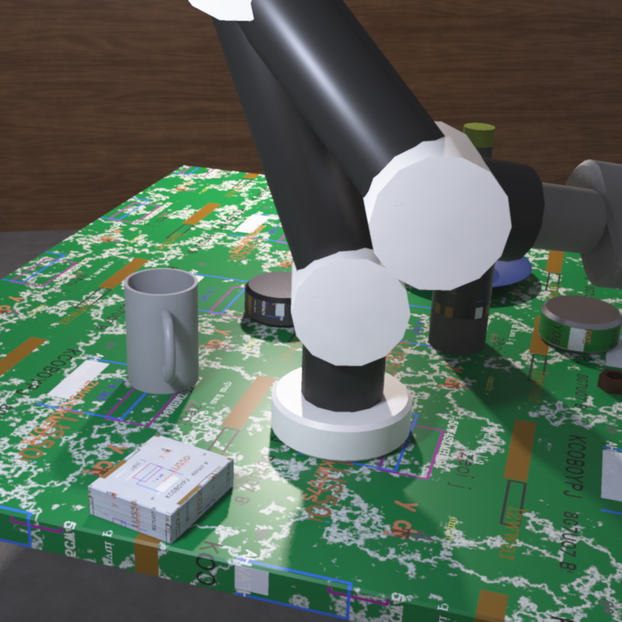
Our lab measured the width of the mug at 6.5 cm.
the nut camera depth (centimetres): 94.1
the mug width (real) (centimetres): 6.5
